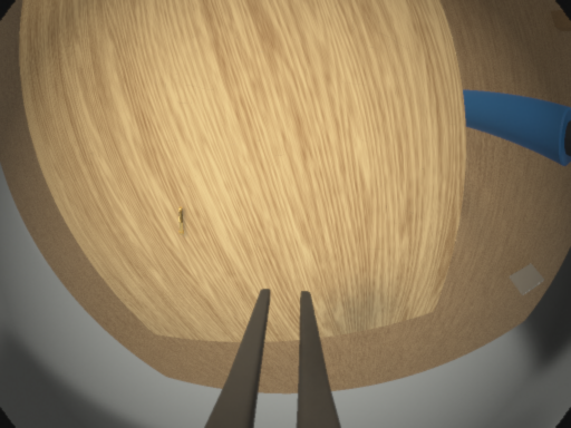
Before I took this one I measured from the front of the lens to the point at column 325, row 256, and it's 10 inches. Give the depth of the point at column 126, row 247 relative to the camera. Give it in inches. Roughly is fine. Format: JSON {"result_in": 11}
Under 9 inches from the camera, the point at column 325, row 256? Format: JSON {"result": false}
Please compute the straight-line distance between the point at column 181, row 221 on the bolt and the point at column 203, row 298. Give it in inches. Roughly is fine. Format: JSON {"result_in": 6}
